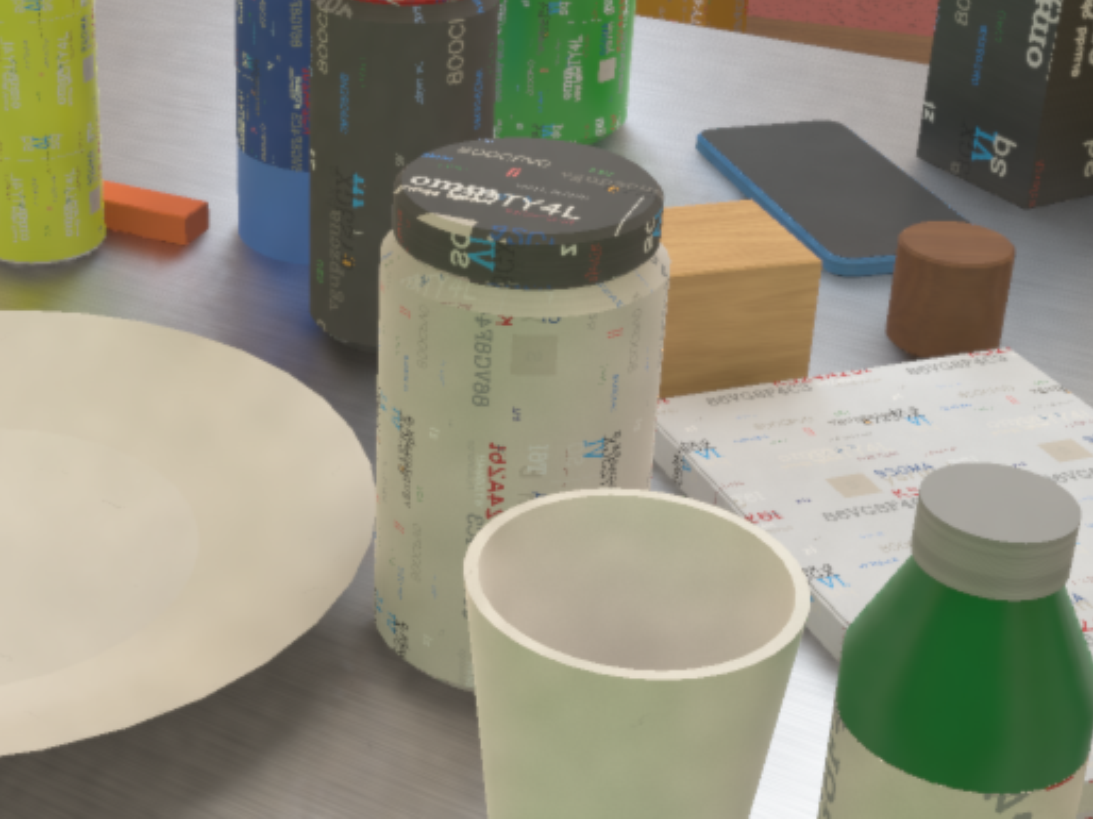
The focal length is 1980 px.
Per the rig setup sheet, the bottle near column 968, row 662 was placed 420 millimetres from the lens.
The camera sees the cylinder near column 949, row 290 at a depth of 769 millimetres.
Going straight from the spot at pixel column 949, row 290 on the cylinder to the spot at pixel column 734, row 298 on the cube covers 103 millimetres.
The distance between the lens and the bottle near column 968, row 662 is 420 millimetres.
